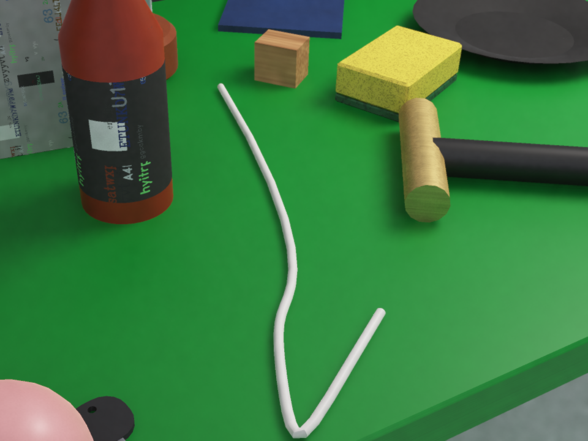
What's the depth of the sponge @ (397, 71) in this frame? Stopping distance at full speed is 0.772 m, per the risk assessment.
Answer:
0.586 m
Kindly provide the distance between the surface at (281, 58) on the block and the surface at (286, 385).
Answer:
0.314 m
